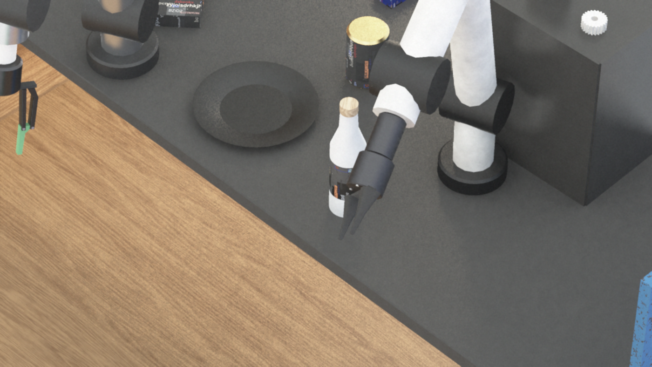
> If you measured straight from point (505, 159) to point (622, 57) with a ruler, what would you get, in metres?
0.31 meters.
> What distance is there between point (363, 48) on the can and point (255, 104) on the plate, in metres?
0.21 meters.
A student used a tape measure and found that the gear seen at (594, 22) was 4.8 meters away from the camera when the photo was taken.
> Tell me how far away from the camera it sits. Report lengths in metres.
4.8 meters.
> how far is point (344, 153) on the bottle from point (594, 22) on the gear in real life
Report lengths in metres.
0.49 meters.
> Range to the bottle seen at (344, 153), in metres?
4.86 meters.
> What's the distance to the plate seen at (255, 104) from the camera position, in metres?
5.17 meters.
